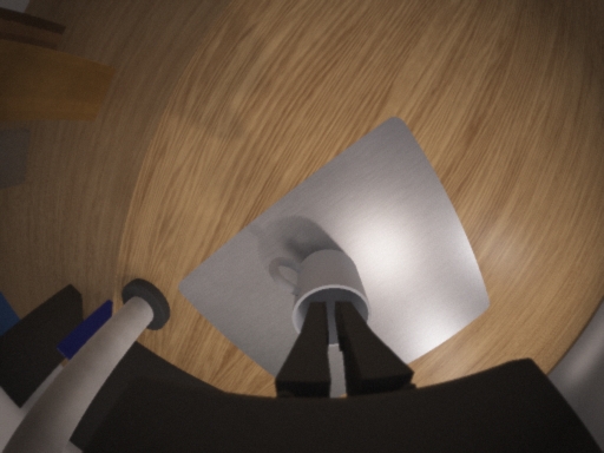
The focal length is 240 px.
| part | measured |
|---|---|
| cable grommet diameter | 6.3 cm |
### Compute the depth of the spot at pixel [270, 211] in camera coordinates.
about 27.6 cm

